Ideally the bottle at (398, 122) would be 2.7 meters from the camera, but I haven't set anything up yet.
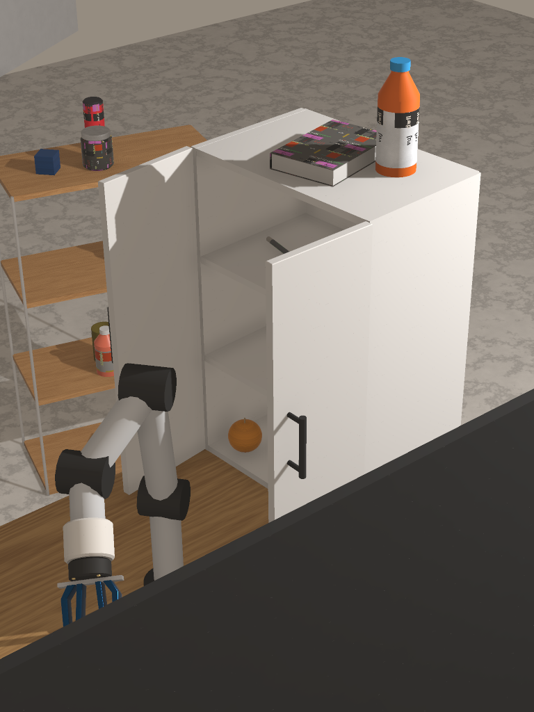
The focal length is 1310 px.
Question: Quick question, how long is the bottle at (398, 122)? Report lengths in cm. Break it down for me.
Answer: Distance ≈ 195.5 cm
Opposite edges: (395, 177), (400, 57)
Apparent size = √((400 - 395)² + (177 - 57)²) = 120 px
Actual size = distance × apparent size / focal length = 195.5 × 120 / 1310 = 17.9 cm
